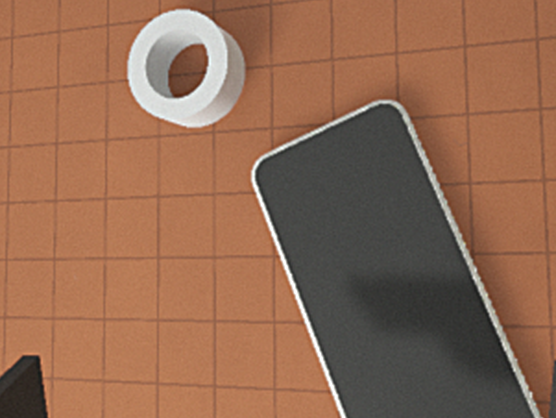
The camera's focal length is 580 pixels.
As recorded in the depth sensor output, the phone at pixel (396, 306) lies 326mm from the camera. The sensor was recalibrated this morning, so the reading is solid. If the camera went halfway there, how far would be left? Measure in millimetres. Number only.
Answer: 163
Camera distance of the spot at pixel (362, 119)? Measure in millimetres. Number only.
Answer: 338
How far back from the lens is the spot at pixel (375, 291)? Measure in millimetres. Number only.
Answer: 331
